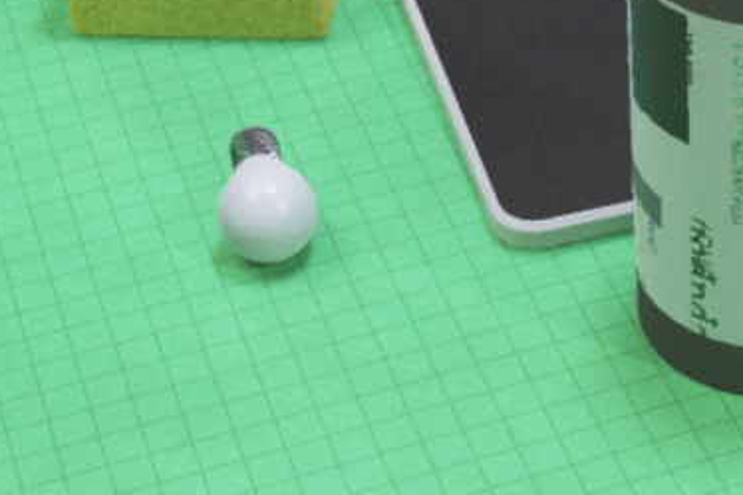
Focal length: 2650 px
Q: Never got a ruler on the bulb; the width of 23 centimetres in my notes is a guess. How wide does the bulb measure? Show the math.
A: Distance: about 60.6 cm
Edges: (226, 186), (317, 205)
Apparent size = sqrt((317 - 226)^2 + (205 - 186)^2) = 93 px
Real size = distance * apparent size / focal length = 60.6 * 93 / 2650 = 2.1 cm
